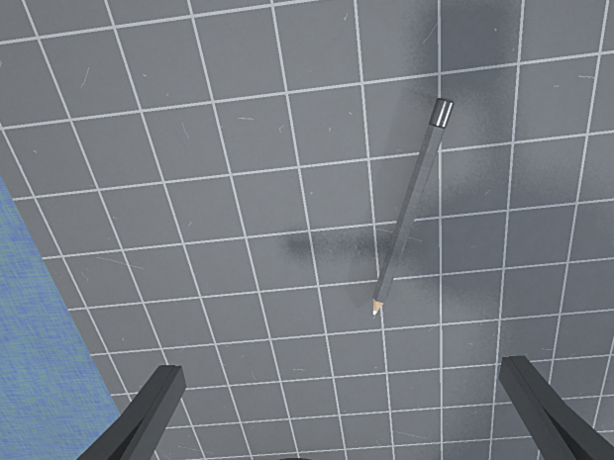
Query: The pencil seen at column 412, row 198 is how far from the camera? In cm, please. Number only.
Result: 19.7
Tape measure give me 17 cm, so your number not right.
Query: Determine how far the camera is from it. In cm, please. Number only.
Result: 17
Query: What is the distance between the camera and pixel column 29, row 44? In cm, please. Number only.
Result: 16.9
